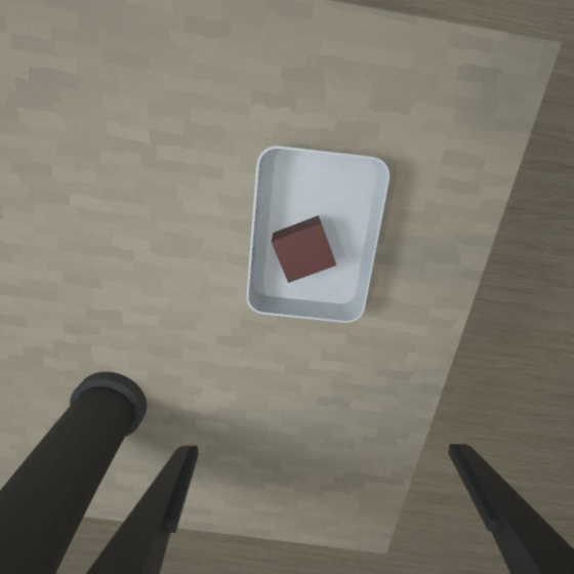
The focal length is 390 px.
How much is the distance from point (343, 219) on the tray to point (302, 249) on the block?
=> about 0.065 m
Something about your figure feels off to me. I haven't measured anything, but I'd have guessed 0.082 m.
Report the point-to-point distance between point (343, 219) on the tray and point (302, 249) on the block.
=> about 0.065 m
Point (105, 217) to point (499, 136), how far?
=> about 0.415 m
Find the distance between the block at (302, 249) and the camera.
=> about 0.386 m
